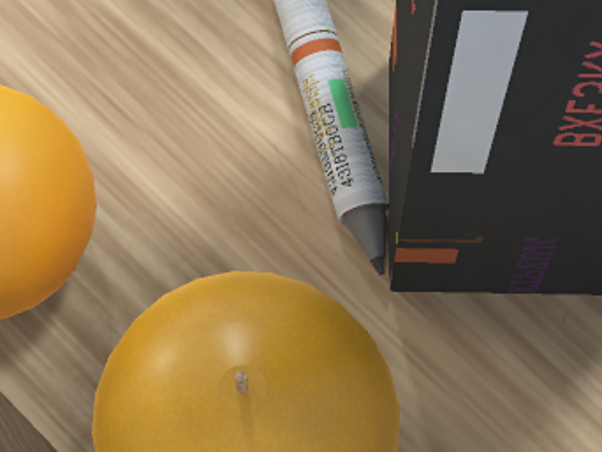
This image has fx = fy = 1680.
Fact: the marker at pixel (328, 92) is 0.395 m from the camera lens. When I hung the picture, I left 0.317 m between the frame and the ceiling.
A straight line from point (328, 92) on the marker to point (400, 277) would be 0.048 m long.
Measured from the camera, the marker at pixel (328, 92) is 0.395 m away.
